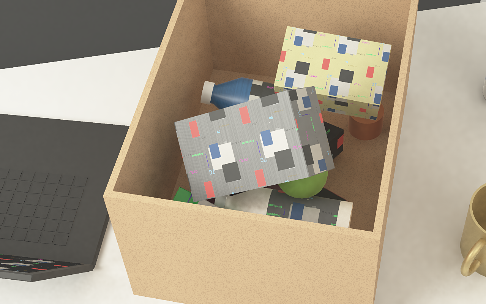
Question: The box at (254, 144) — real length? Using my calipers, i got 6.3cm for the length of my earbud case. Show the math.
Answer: Distance from the camera ~ 105.8 cm
Edges: (184, 162), (324, 127)
Size in the image = sqrt((324 - 184)**2 + (162 - 127)**2) = 144 px
Focal length ~ 920 px
True size = distance from the camera * size in the image / focal length = 105.8 * 144 / 920 = 16.6 cm
